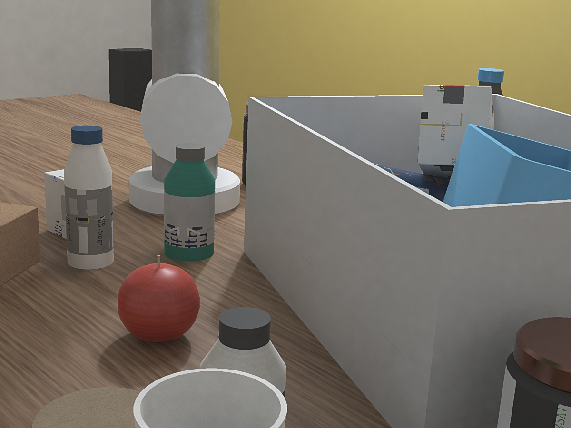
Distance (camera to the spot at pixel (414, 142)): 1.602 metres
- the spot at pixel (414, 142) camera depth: 1.602 metres
